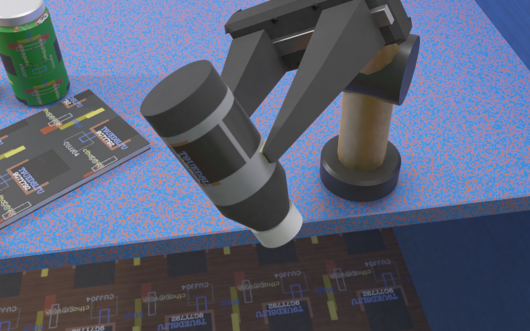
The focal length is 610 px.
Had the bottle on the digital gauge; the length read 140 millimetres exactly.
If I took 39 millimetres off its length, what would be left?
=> 101 millimetres.
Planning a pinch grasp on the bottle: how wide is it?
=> Around 52 millimetres.
